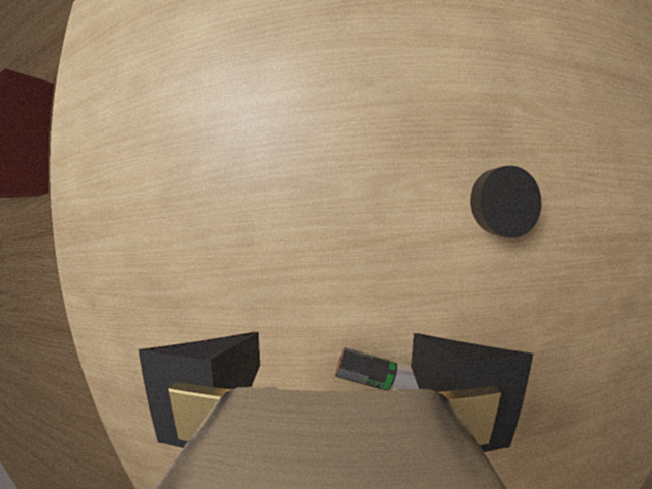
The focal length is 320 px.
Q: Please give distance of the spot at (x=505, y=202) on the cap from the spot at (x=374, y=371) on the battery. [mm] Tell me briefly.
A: Estimated: 132 millimeters.
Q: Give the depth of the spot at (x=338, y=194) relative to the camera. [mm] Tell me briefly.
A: Roughly 197 millimeters.
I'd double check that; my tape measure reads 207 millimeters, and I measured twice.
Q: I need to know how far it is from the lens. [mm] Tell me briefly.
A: That's 207 millimeters.
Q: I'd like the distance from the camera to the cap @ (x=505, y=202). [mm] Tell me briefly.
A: 175 millimeters from the camera.
